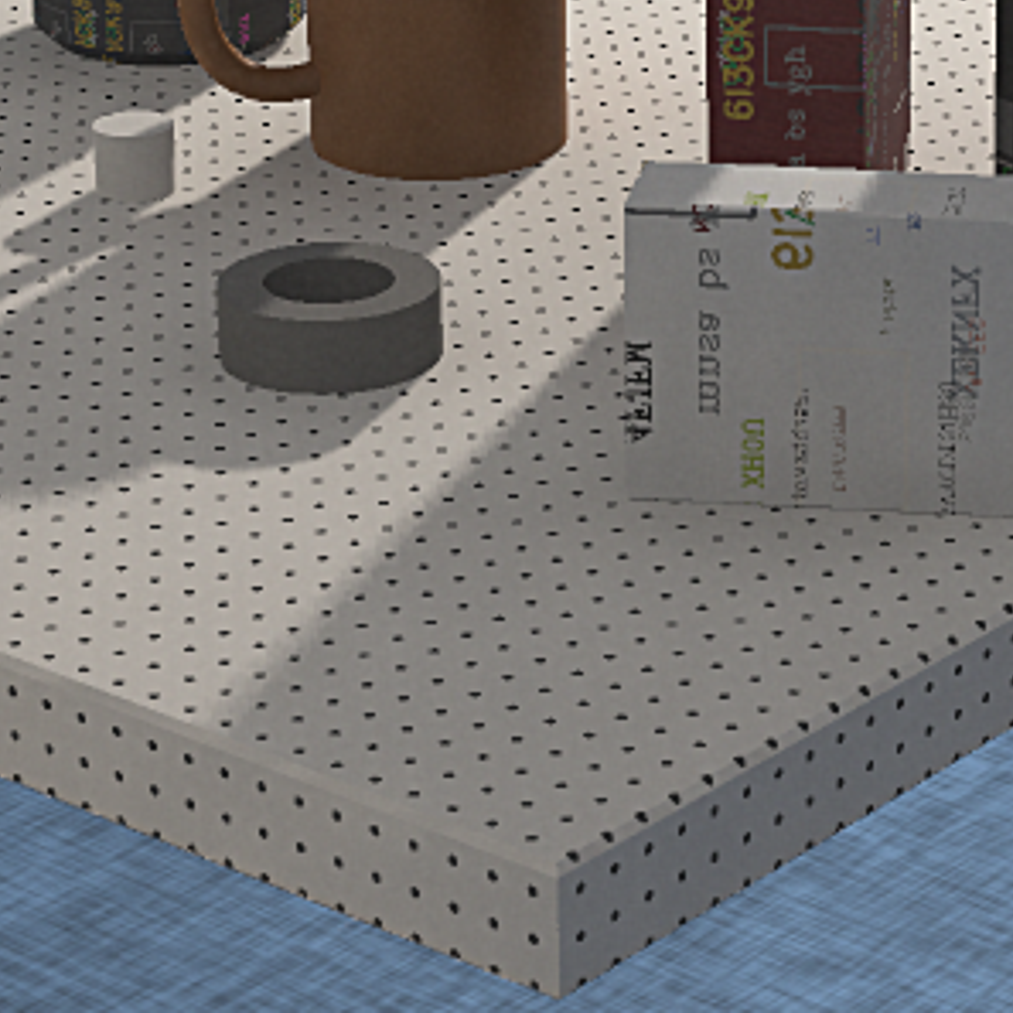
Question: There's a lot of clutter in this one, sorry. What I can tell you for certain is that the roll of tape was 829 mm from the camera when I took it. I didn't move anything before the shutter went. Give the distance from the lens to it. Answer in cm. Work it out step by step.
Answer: Distance = 82.9 cm (given)
No estimate is needed, so the answer is 82.9 cm.
